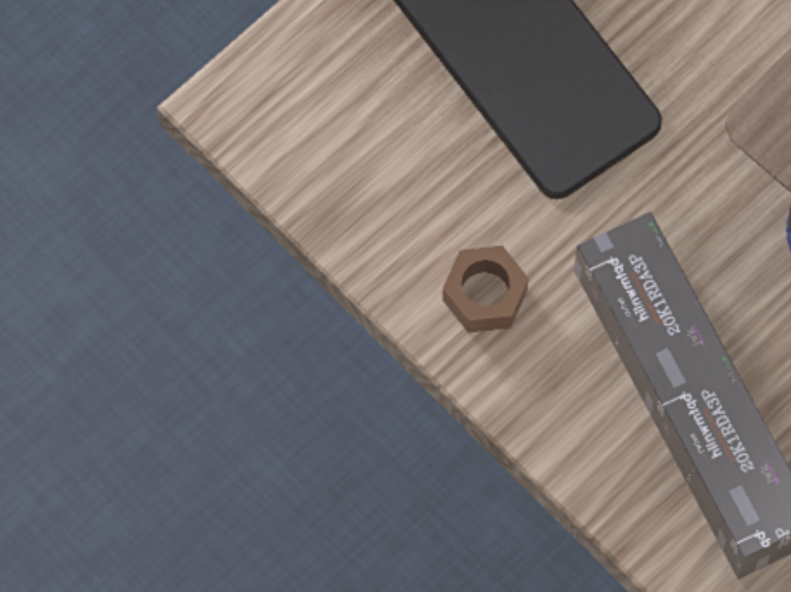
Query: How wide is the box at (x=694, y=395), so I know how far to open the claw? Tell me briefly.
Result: Maybe 0.05 metres.
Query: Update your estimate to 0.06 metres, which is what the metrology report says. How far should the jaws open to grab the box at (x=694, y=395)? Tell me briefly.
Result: Based on your figure, 0.06 metres.
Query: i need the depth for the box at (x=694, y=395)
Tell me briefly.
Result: 2.98 metres from the camera.
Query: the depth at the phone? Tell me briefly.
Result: That's 3.1 metres.
